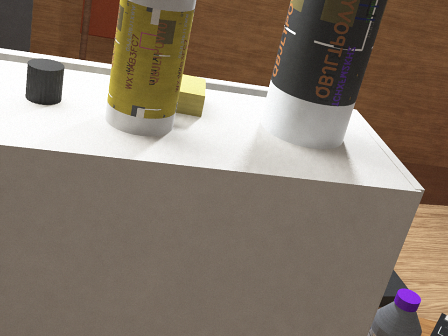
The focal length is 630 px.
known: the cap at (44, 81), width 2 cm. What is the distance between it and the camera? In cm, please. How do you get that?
Real size ≈ 2.0 cm (as stated)
Edges: (26, 80), (62, 83)
Apparent size = sqrt((62 - 26)^2 + (83 - 80)^2) = 36 px
Depth = focal length * real size / apparent size = 630 * 2.0 / 36 = 35.0 cm
